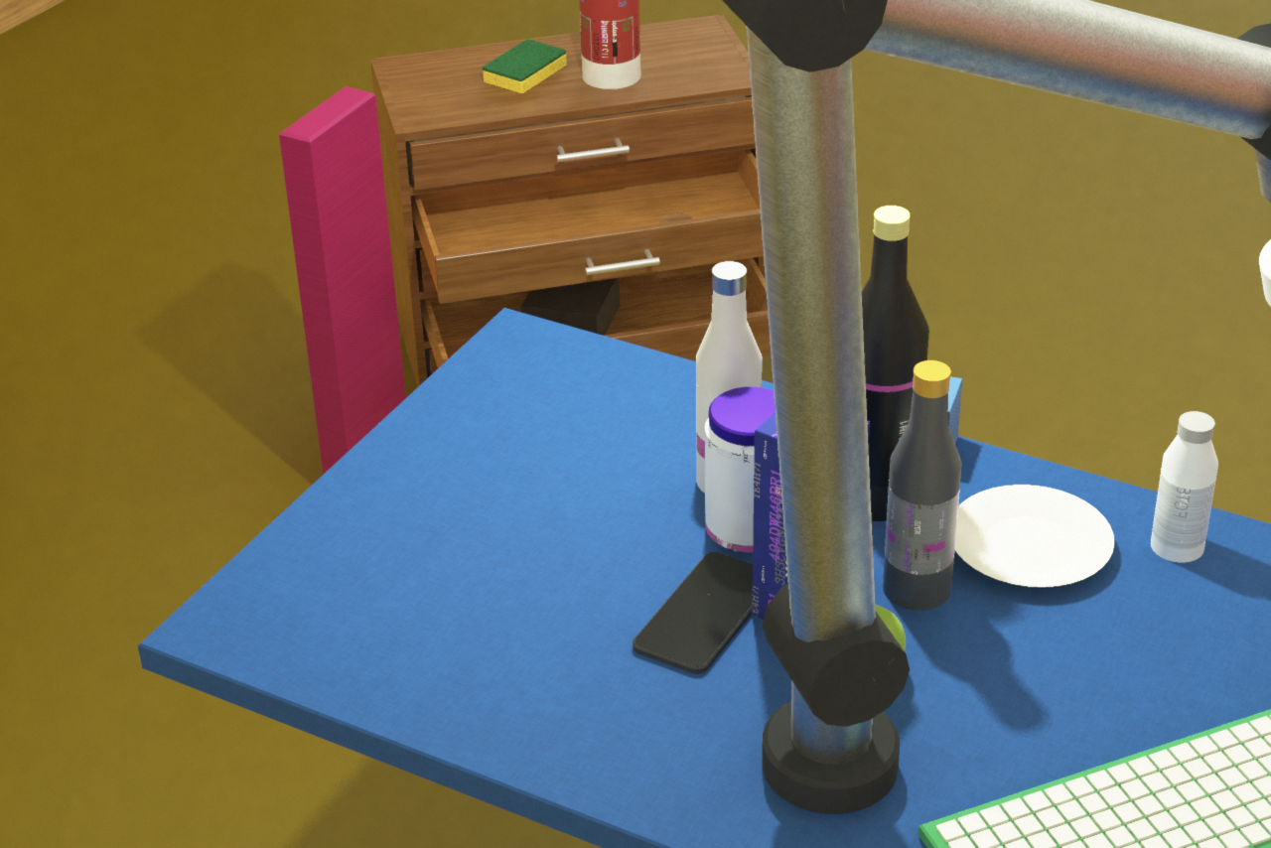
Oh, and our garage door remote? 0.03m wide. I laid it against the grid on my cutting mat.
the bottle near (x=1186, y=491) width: 0.05m
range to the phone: 1.88m
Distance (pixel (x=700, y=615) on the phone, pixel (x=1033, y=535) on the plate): 0.32m
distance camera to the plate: 1.96m
